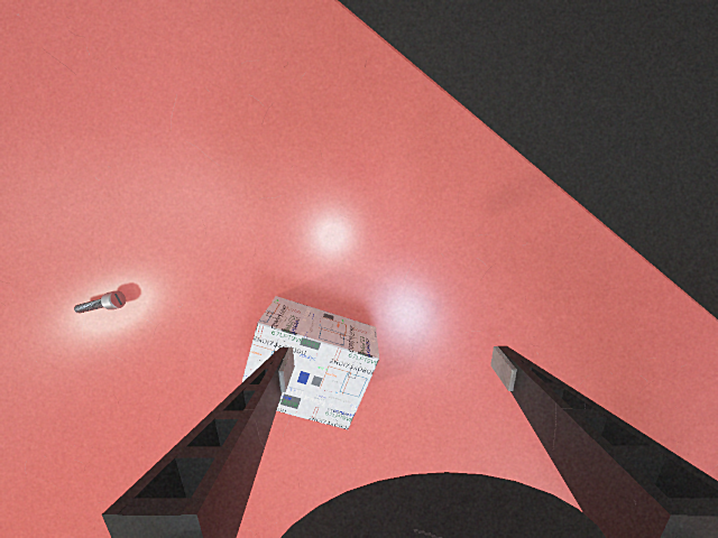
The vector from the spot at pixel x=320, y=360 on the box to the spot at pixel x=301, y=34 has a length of 8.7 in.
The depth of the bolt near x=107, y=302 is 8.9 in.
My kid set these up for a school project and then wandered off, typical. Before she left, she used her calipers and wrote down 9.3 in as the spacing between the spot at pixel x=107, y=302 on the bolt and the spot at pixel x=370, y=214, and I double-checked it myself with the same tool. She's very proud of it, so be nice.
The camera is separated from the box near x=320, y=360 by 8.6 in.
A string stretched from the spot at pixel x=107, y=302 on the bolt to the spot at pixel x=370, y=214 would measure 9.3 in.
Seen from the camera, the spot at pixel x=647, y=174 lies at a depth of 44.2 in.
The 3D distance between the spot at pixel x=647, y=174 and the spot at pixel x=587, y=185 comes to 9.2 in.
